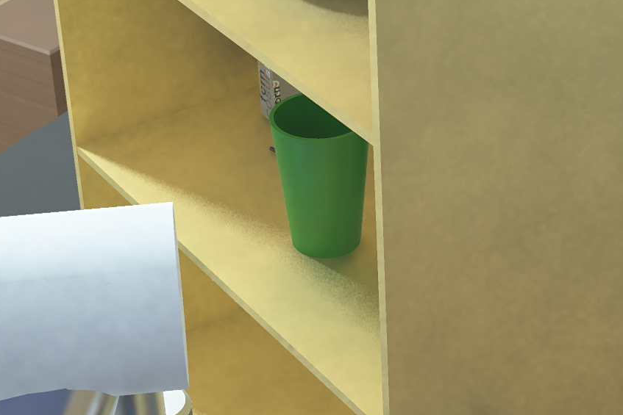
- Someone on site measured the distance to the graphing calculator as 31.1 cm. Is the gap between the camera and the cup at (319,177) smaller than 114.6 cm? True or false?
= false
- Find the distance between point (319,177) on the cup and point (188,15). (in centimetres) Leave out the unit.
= 25.7
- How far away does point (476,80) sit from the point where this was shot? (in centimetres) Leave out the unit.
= 113.4
